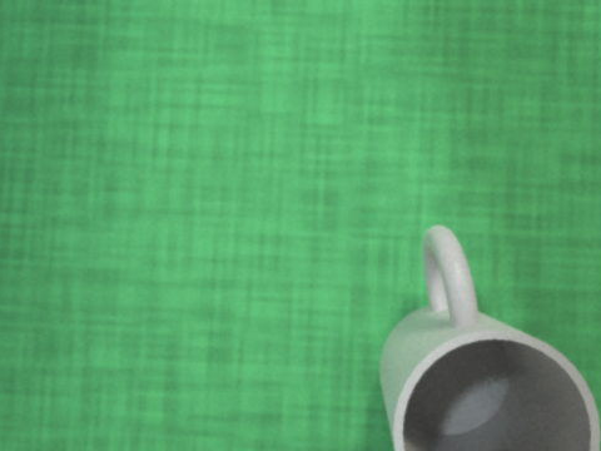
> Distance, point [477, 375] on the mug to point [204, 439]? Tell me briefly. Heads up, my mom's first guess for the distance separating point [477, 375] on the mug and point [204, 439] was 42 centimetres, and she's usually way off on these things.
Around 14 centimetres, point to point.
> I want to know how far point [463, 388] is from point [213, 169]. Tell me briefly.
16 centimetres or so.
